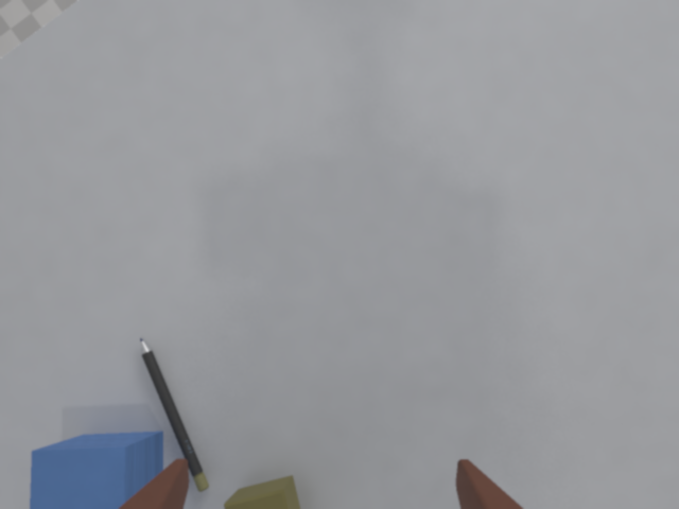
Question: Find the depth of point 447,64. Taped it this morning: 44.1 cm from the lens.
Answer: 44.1 cm

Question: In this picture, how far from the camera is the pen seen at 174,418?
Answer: 40.6 cm

